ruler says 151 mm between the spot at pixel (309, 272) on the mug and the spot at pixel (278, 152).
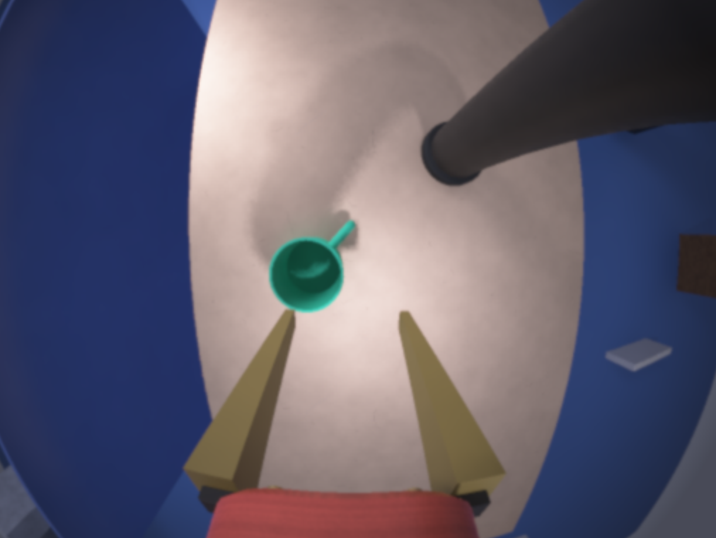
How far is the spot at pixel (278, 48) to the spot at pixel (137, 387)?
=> about 740 mm
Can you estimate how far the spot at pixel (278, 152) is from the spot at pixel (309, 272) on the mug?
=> 151 mm
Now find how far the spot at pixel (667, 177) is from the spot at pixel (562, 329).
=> about 1950 mm
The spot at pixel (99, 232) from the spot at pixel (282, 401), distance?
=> about 483 mm
